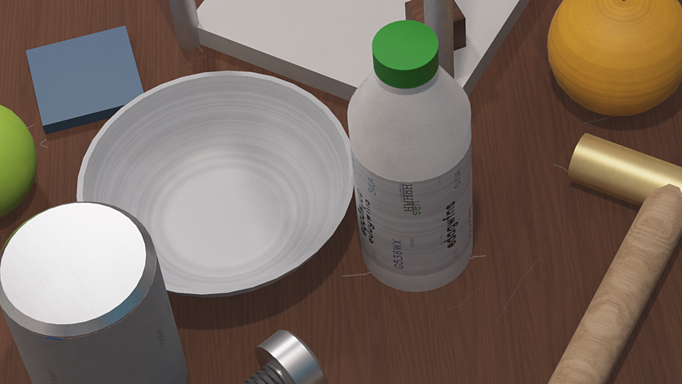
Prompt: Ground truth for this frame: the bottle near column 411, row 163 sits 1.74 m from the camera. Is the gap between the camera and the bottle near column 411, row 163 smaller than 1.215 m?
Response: no

